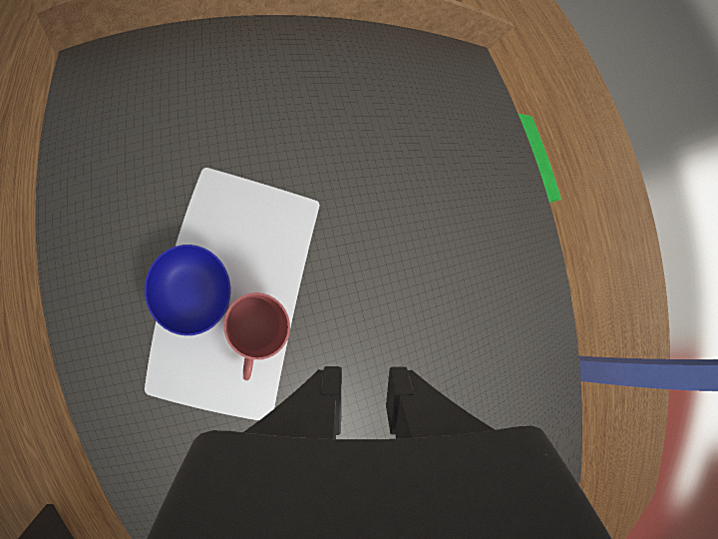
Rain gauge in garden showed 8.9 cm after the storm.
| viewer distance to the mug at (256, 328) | 47 cm |
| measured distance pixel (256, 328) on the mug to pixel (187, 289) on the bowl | 12.1 cm |
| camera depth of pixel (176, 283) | 43.1 cm |
